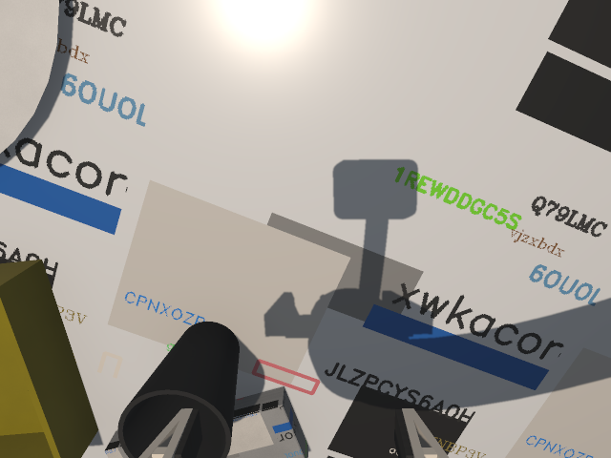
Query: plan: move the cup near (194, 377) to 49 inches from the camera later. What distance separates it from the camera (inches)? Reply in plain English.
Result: 10.2 inches or so.
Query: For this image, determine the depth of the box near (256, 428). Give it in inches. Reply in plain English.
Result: The box near (256, 428) sits about 13.2 inches away.
